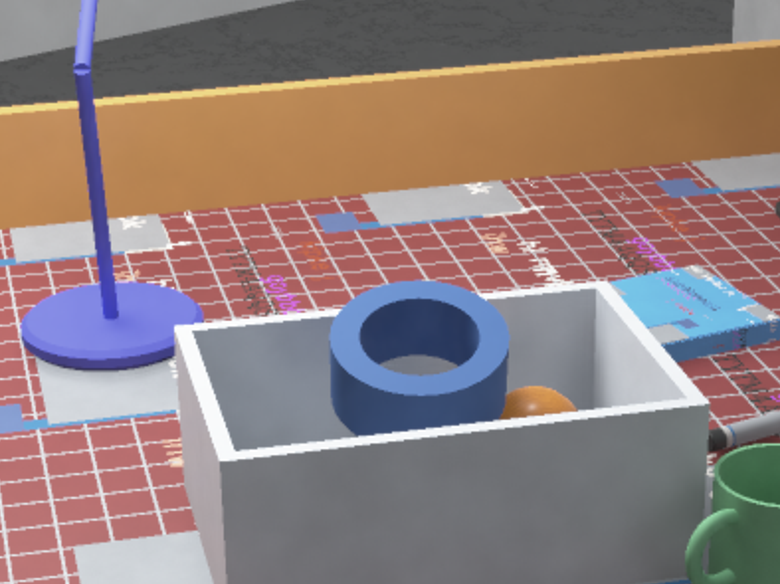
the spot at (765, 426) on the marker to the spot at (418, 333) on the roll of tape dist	0.3 metres
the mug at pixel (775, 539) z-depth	1.3 metres
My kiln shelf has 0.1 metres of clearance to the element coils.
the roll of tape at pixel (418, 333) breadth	0.1 metres
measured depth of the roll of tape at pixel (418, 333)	1.4 metres
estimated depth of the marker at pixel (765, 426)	1.5 metres
